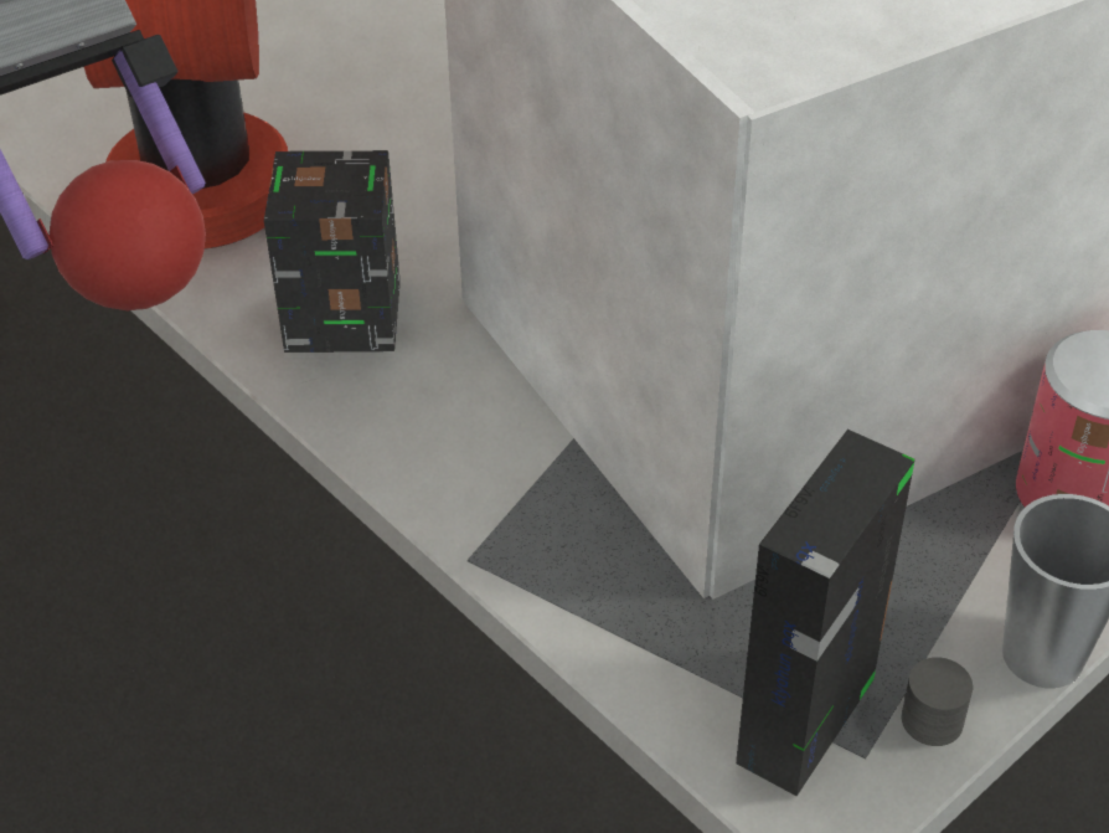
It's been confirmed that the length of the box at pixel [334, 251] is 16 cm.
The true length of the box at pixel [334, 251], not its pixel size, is 16 cm.
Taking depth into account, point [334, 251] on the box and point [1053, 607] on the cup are 59.3 cm apart.
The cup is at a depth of 114.7 cm.
